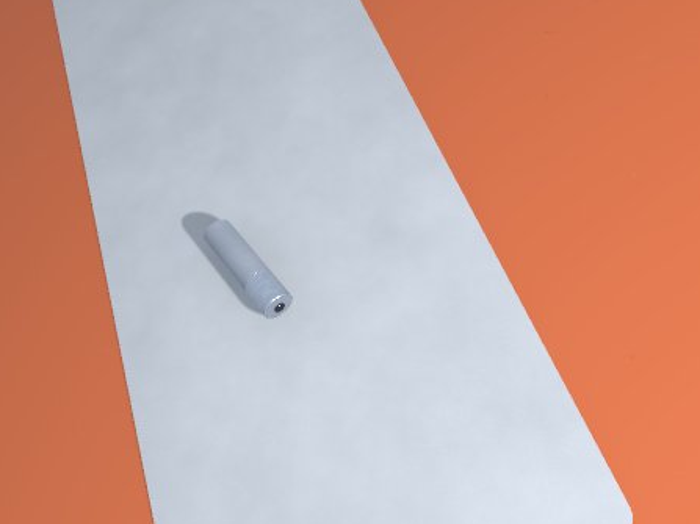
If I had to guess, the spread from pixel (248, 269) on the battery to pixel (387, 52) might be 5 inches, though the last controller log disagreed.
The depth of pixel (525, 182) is 14 inches.
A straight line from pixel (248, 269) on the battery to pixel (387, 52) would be 7 inches long.
